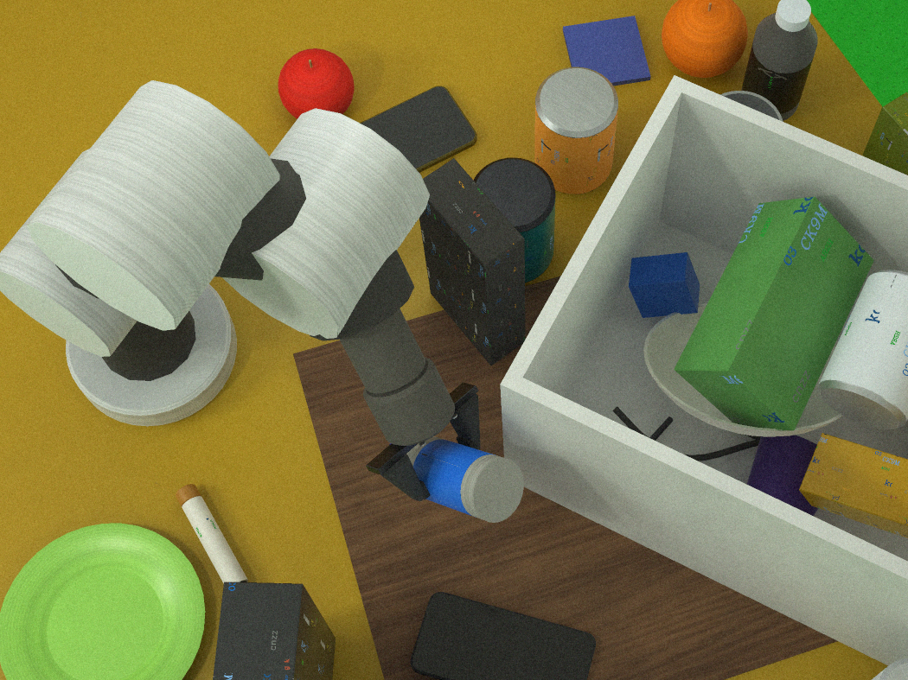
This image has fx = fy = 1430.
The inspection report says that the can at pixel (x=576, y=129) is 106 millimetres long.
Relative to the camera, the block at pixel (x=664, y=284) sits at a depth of 1081 millimetres.
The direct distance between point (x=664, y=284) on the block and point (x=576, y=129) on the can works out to 138 millimetres.
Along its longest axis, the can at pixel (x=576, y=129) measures 106 millimetres.
